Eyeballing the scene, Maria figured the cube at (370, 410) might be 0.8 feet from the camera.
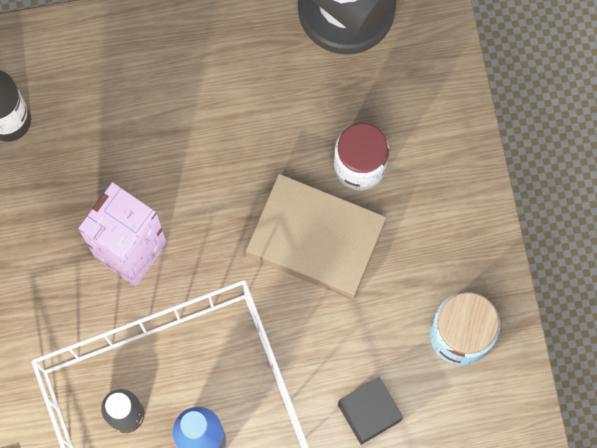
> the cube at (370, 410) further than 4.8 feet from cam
yes
